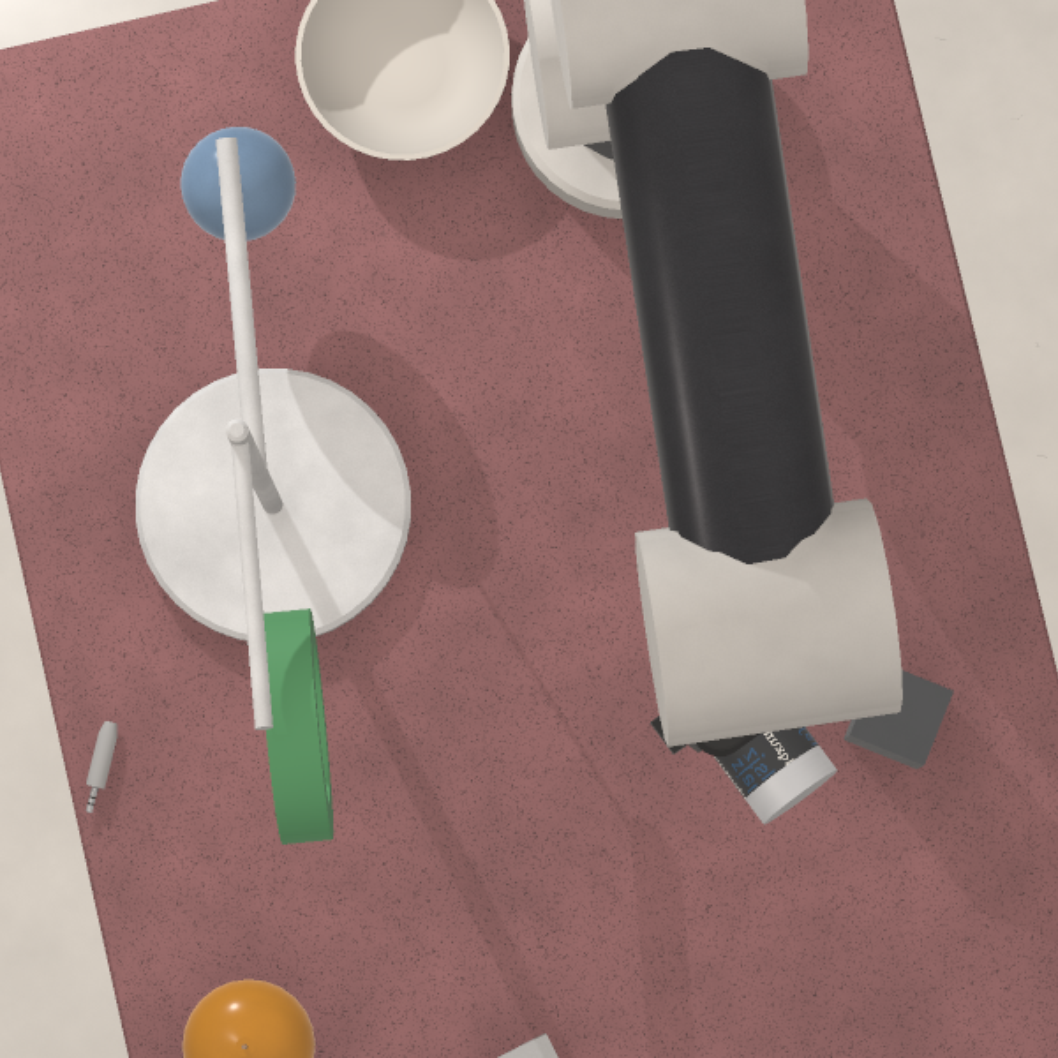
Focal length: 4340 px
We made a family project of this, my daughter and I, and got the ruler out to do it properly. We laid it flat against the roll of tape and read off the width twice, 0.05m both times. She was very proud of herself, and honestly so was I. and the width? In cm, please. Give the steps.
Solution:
Actual size ≈ 5.0 cm (given)
There's nothing to calculate: the width is 5.0 cm.
